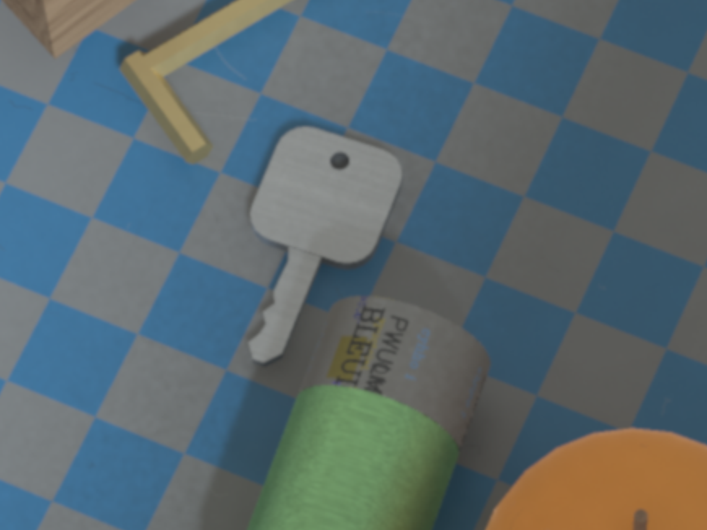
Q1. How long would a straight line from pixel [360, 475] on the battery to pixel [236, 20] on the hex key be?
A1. 11.8 cm

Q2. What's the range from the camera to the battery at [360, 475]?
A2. 81.3 cm

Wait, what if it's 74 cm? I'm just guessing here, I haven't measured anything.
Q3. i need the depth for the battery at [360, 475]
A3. 81.3 cm

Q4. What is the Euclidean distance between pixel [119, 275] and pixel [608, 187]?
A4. 10 cm

